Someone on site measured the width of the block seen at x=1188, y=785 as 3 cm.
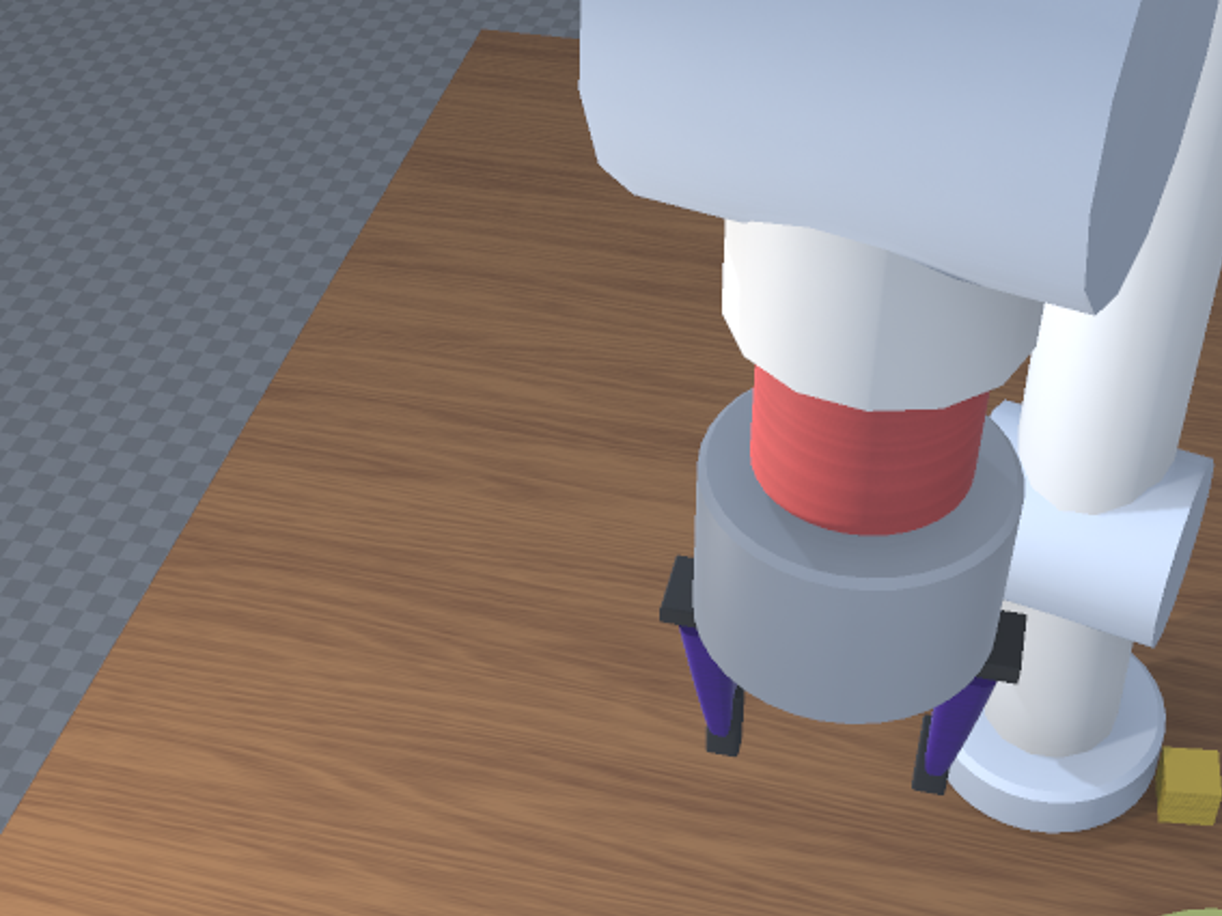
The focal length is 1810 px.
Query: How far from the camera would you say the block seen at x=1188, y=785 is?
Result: Around 86.2 cm
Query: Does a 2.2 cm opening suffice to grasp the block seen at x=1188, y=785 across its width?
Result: Nope
